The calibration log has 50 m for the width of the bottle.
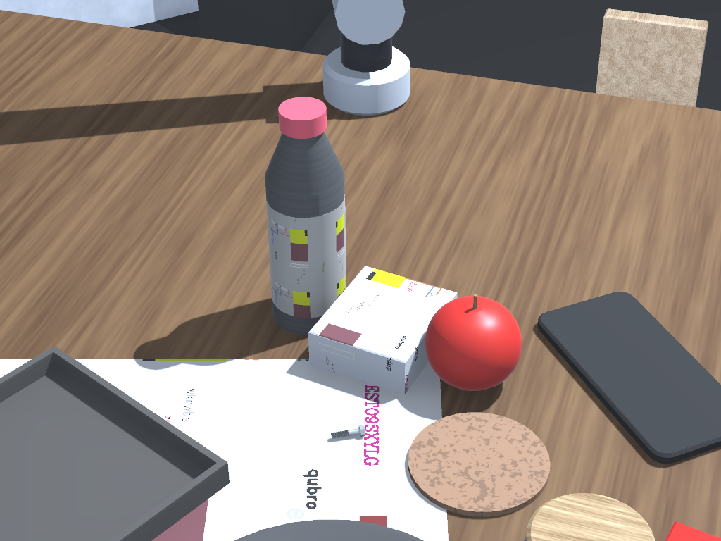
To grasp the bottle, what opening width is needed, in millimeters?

About 50 mm, going by the photo. Is 50 m a typo?

